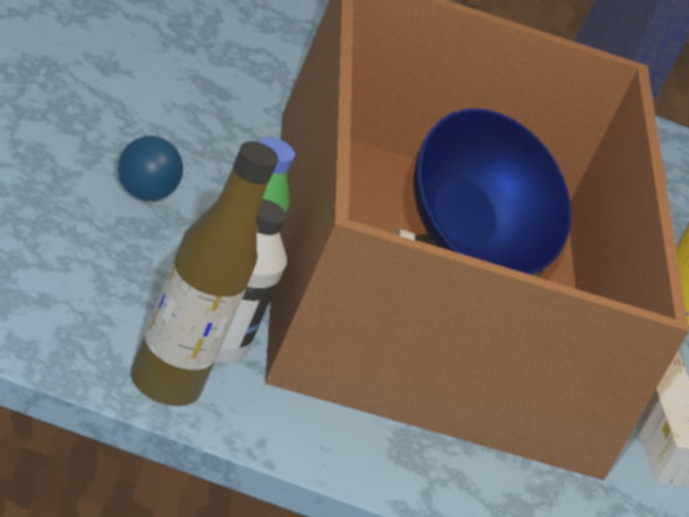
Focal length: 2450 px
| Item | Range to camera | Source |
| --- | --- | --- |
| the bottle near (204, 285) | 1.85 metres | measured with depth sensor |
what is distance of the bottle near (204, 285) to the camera 1.85 metres.
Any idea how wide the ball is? 0.06 metres.
